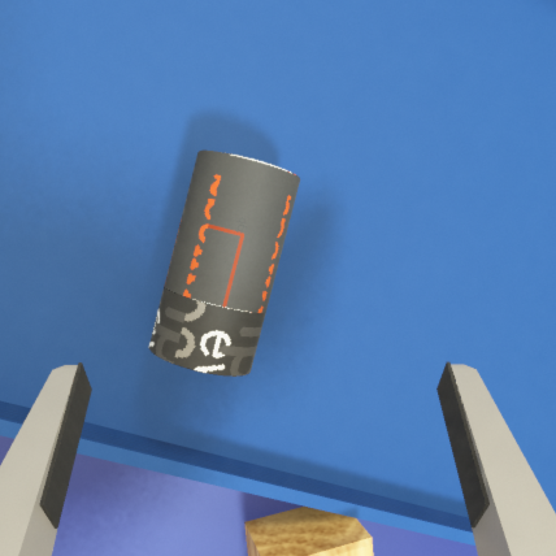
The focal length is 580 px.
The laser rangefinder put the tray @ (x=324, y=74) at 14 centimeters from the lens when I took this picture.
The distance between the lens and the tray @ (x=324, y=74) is 14 centimeters.
